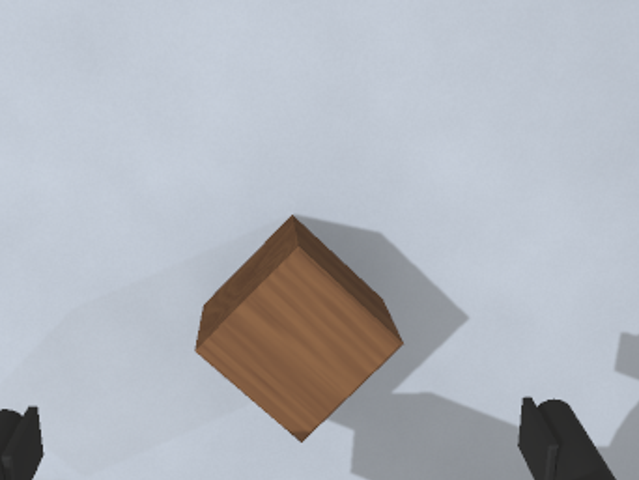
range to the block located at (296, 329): 18.7 centimeters.
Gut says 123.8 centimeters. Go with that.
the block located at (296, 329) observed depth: 18.7 centimeters.
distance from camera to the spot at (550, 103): 21.3 centimeters.
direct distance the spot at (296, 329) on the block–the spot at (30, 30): 9.8 centimeters.
